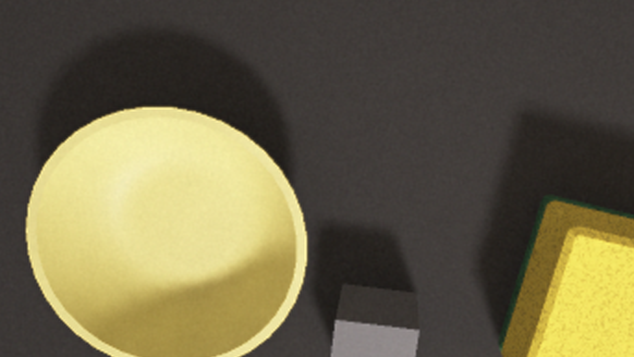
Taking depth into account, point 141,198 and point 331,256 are 2.6 inches apart.
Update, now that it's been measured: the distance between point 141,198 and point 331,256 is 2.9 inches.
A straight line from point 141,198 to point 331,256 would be 2.9 inches long.
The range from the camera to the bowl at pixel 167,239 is 9.4 inches.
